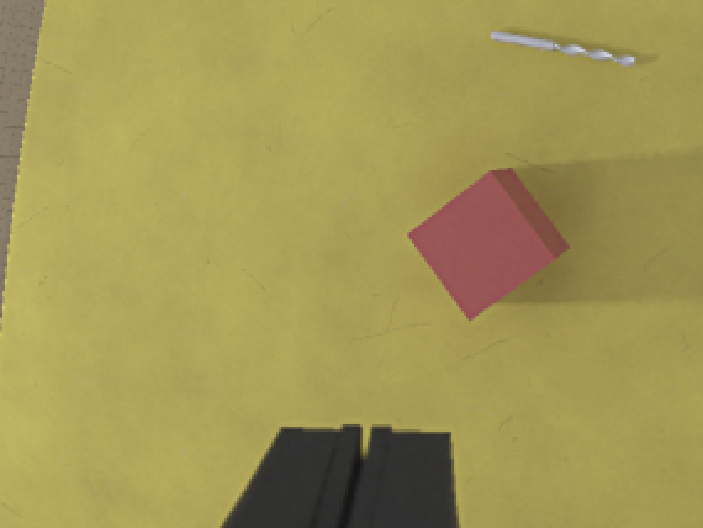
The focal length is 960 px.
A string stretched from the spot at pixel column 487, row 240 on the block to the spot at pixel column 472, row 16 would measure 0.098 m.
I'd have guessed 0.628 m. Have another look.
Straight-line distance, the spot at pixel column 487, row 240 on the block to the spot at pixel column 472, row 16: 0.098 m.
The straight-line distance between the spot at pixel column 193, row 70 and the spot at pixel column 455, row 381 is 0.182 m.
